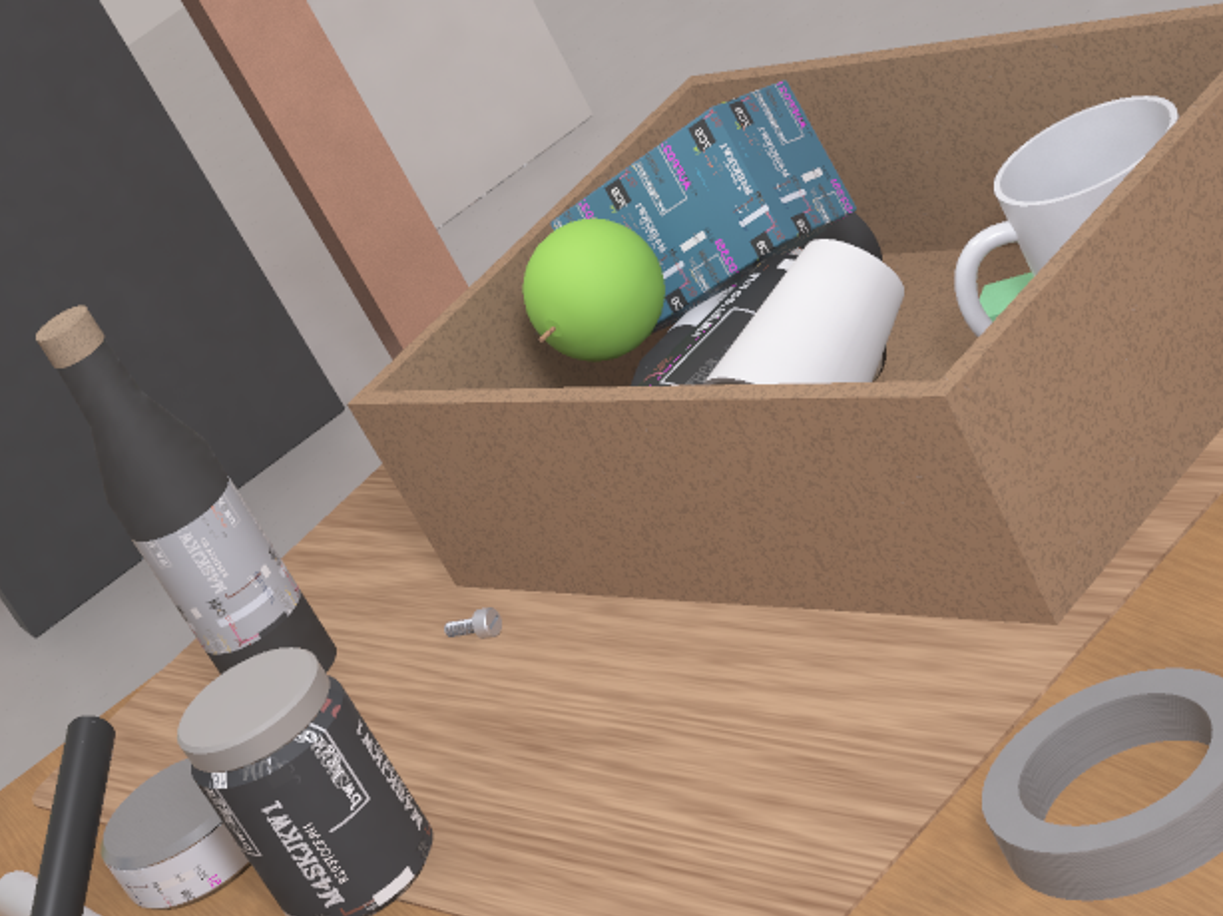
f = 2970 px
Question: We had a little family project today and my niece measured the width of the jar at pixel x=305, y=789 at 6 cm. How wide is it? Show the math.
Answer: Physical size ≈ 6.0 cm, as given
No estimate is needed, so the answer is 6.0 cm.
